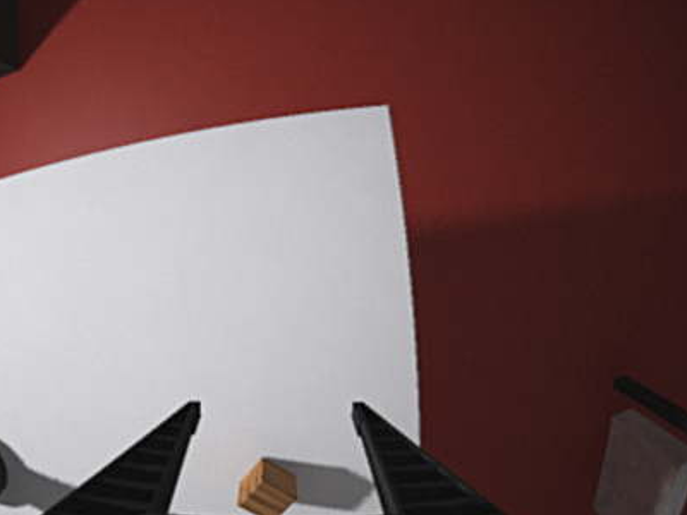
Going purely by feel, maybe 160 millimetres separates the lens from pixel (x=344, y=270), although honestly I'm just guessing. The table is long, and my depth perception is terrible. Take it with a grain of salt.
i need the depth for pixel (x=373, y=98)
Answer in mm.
about 1120 millimetres
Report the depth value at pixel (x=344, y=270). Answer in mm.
about 319 millimetres
